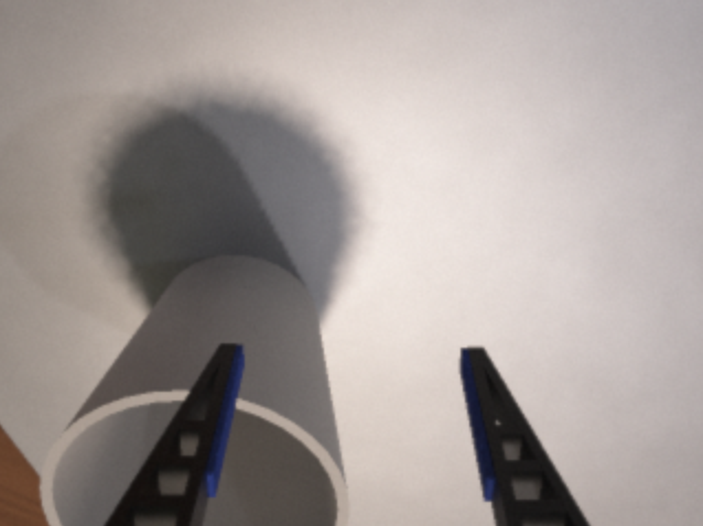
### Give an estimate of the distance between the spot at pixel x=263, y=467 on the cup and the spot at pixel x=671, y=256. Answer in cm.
About 14.9 cm.

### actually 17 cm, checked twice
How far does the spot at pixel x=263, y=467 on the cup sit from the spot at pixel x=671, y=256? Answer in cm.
17 cm.

